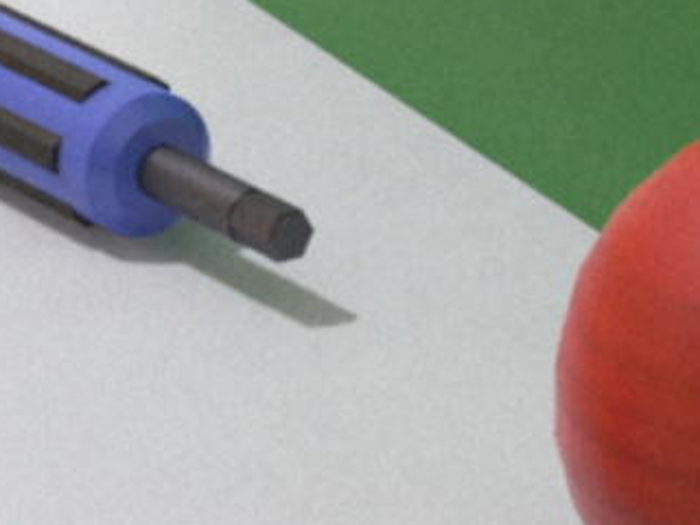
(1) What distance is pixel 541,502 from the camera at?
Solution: It's 0.664 m away.
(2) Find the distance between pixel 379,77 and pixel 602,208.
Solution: I'd say 0.074 m.
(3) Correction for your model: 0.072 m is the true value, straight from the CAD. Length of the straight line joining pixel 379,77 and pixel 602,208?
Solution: According to the information above, 0.072 m.
